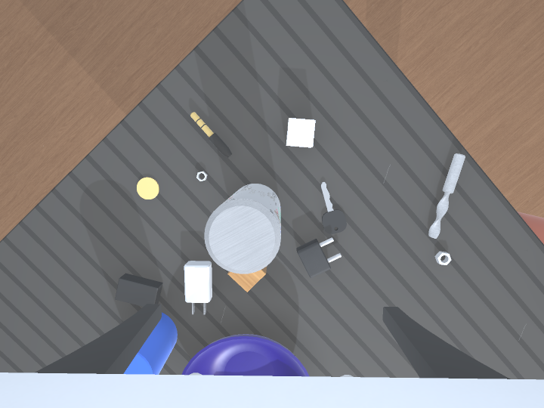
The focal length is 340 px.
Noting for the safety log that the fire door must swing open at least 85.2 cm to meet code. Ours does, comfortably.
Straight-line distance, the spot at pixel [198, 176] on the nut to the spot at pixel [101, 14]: 121.1 cm.
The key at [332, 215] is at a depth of 35.8 cm.
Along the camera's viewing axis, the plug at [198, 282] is 35.6 cm out.
